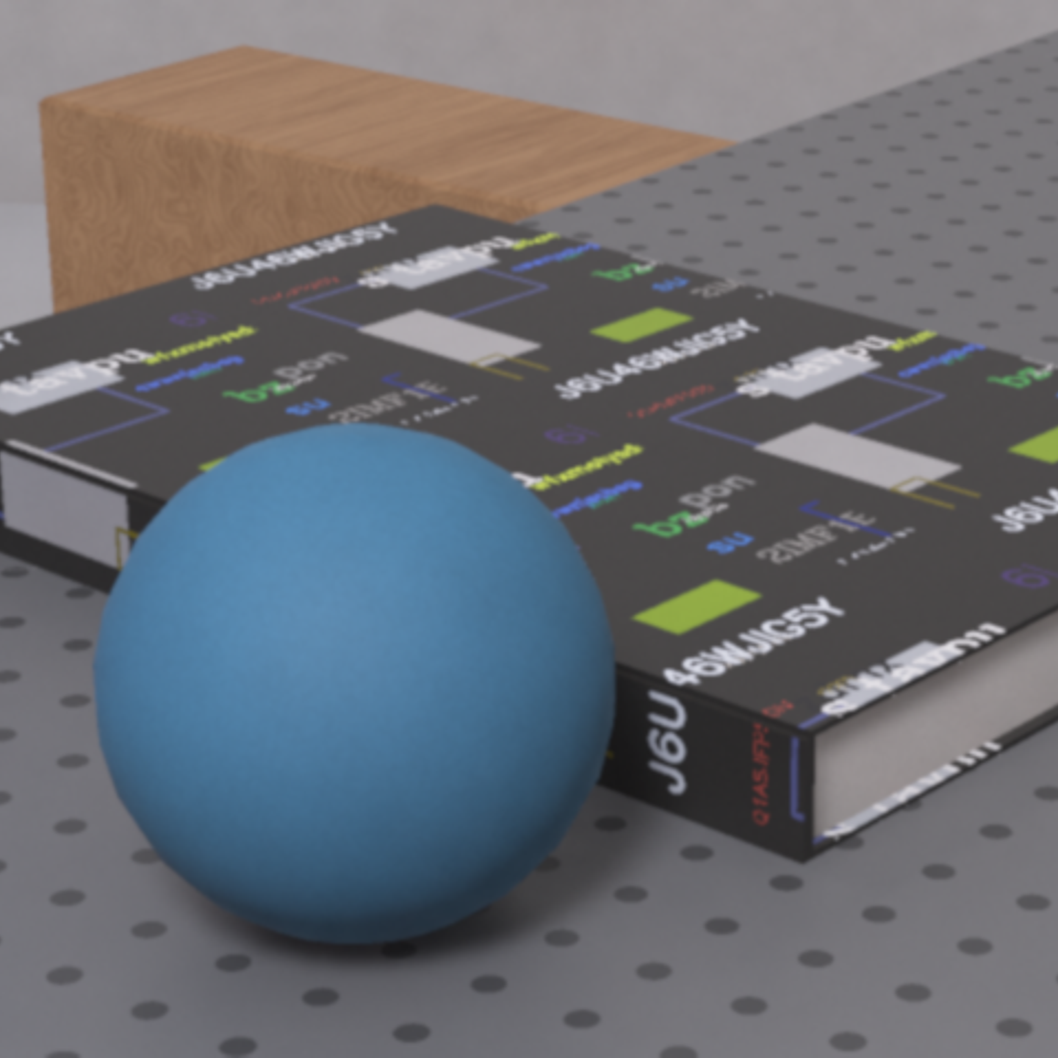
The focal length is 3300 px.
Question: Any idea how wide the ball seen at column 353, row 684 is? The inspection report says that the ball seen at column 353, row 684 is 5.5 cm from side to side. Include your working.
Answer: True span ≈ 5.5 cm (your figure)
So the width is 5.5 cm.
